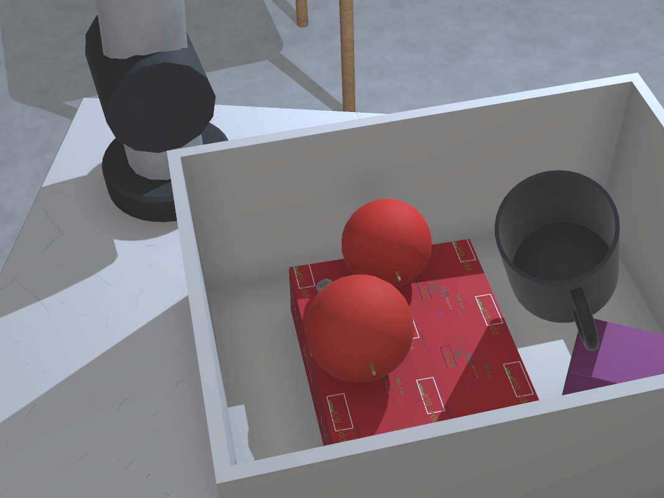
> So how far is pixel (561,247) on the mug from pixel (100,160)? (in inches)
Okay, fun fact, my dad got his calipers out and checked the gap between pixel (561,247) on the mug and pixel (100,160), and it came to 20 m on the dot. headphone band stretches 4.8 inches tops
About 19.9 inches, going by the photo. Is 20 m a typo?
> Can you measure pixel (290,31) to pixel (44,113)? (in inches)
24.6 inches
